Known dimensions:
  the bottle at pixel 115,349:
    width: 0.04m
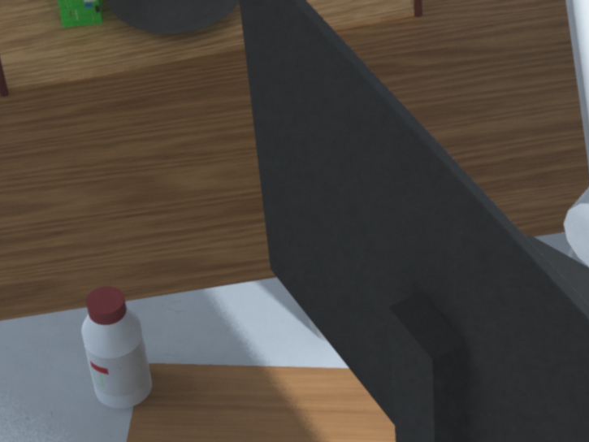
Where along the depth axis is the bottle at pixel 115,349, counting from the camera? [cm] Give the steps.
Actual size ~ 4.0 cm (your figure)
Endpoints: (86, 352), (143, 341)
Size in pixels = sqrt((143 - 86)**2 + (352 - 341)**2) = 58 px
Focal length ~ 1930 px
Depth = focal length * actual size / size in pixels = 1930 * 4.0 / 58 = 133.1 cm
